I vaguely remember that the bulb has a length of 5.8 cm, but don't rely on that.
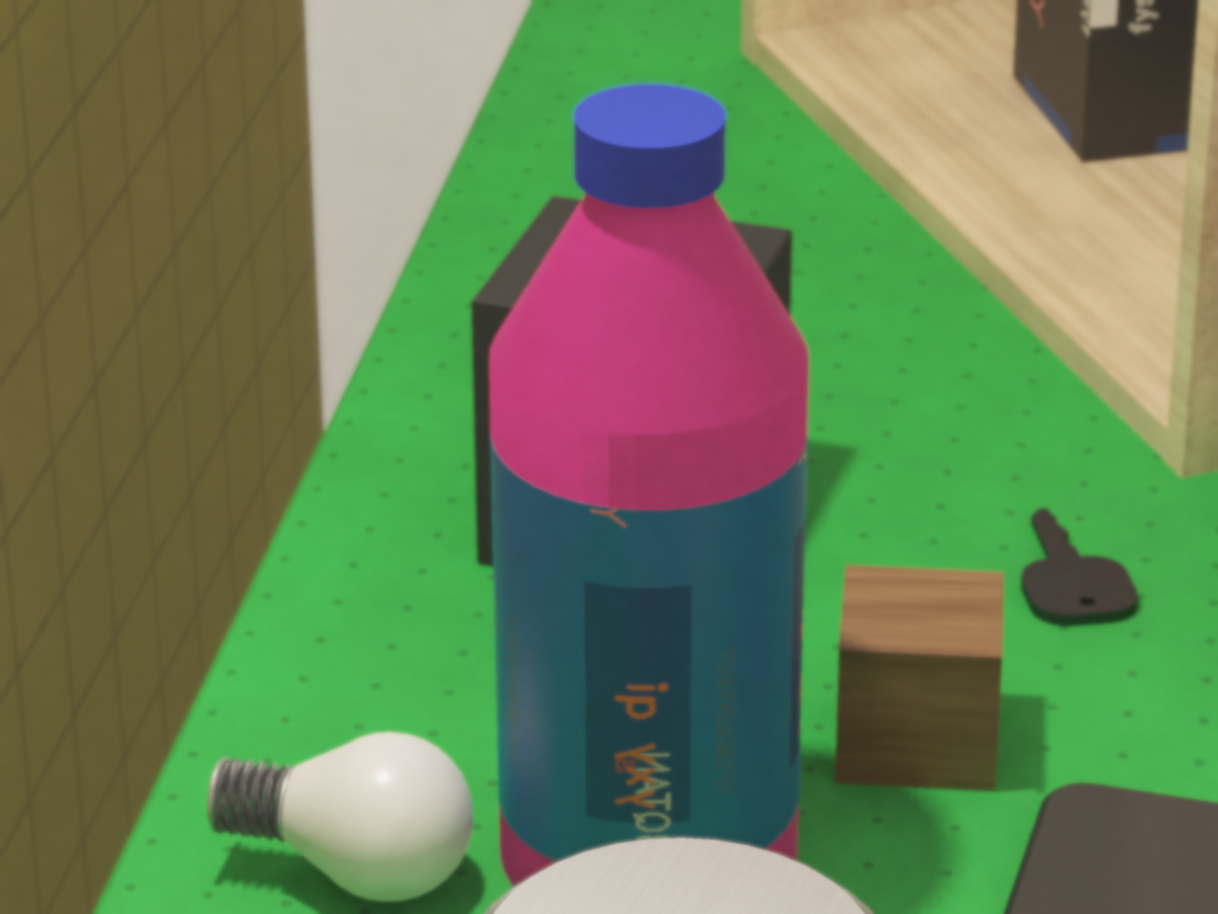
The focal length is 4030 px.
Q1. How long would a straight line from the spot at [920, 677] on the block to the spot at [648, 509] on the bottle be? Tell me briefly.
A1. About 11.2 cm apart.

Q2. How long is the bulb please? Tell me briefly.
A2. Roughly 4.9 cm at its longest.

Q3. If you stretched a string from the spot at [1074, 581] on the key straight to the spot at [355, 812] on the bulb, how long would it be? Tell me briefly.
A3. ~21.3 cm

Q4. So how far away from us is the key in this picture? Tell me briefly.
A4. The key sits about 97.2 cm away.

